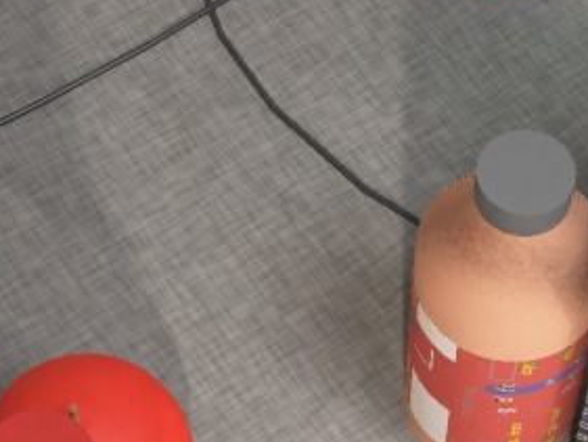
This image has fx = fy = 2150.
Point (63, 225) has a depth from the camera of 32.6 inches.
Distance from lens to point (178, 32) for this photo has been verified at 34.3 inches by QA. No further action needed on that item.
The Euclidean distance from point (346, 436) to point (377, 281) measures 2.5 inches.
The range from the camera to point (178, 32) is 34.3 inches.
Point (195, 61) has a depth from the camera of 34 inches.
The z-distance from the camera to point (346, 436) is 30.8 inches.
